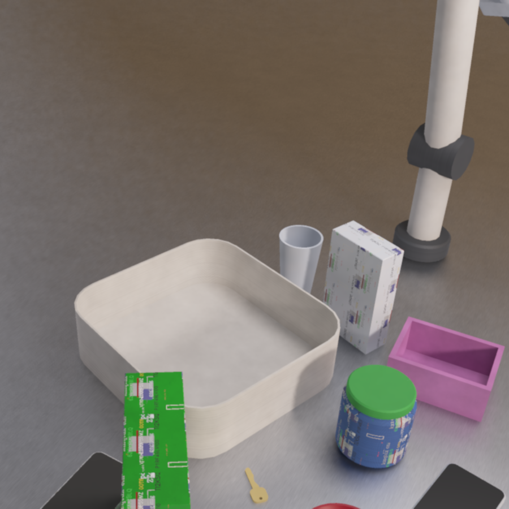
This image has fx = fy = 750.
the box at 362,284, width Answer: 0.104 meters or so.
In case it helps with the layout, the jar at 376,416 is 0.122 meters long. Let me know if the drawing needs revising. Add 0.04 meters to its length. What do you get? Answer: That comes to 0.162 meters.
